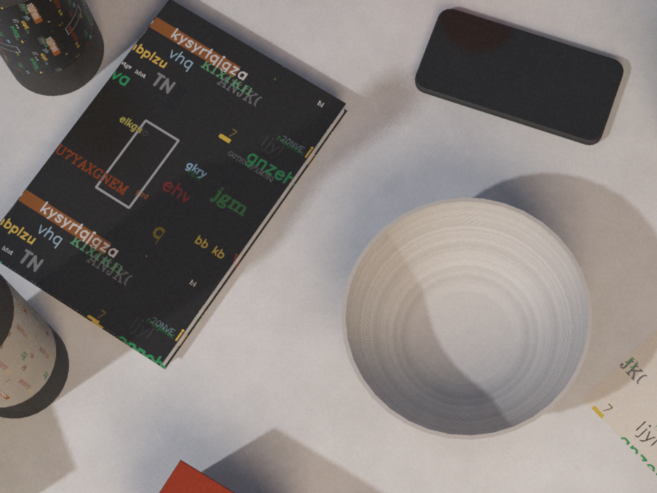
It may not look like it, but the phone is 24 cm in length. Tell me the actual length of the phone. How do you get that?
Real size ≈ 24.0 cm (your figure)
Answer: 24.0 cm
